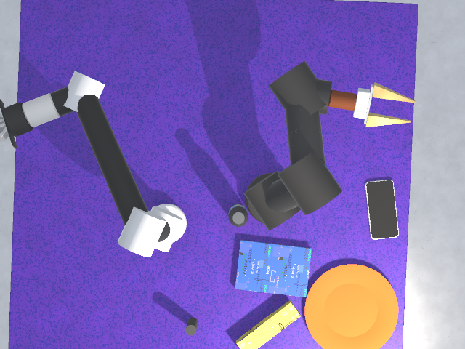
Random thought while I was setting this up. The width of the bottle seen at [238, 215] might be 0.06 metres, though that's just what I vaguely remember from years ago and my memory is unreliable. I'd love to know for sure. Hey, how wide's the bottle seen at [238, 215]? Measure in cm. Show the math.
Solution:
Distance ≈ 179.1 cm
Edges: (229, 215), (248, 215)
Size in the image = 248 - 229 = 19 px
Focal length ≈ 700 px
Real size = distance * size in the image / focal length = 179.1 * 19 / 700 = 4.9 cm
